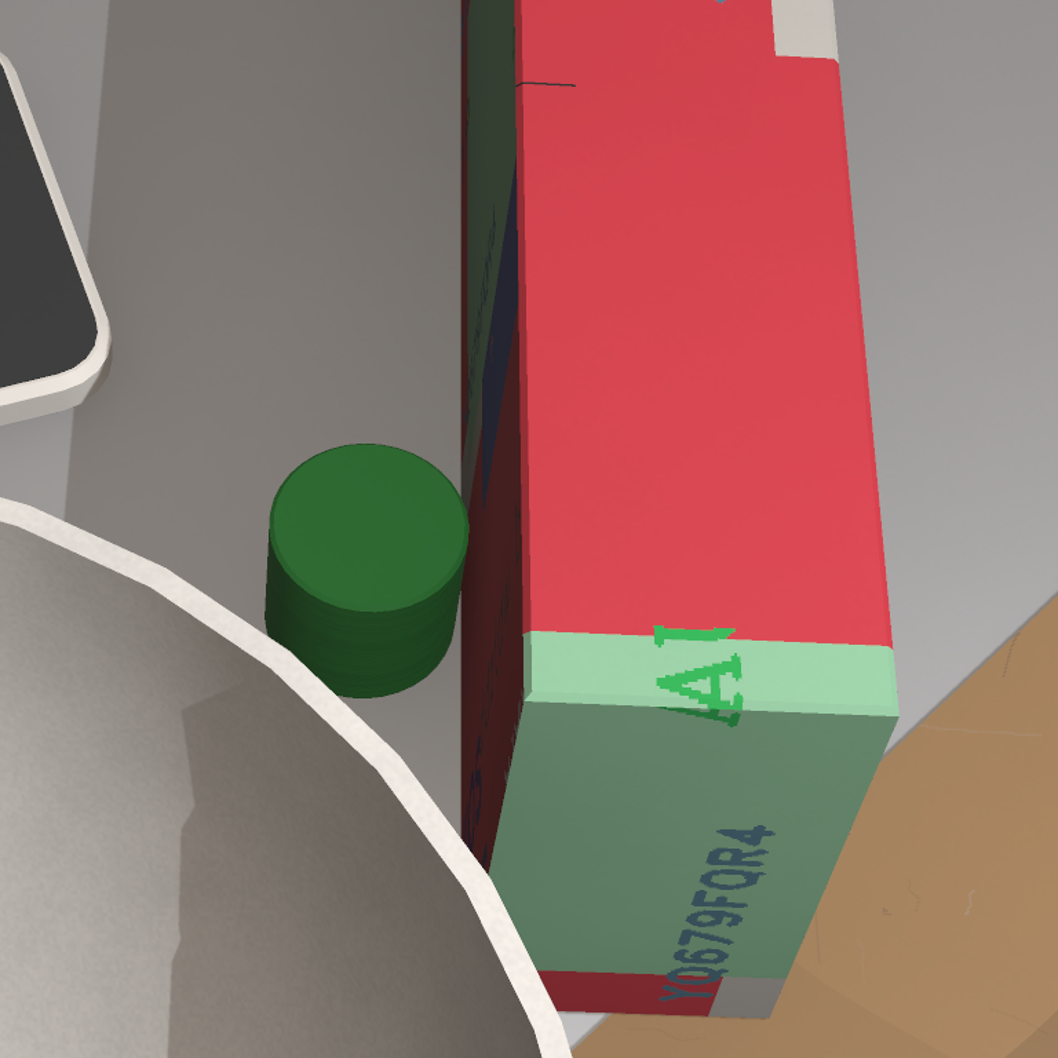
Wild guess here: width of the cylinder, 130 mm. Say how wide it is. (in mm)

26 mm

